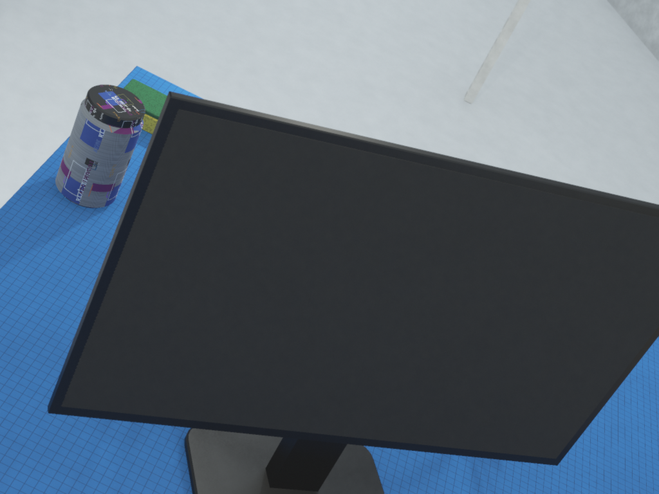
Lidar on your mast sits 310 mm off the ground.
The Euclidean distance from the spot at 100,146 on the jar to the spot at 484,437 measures 565 mm.
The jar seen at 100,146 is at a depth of 1358 mm.
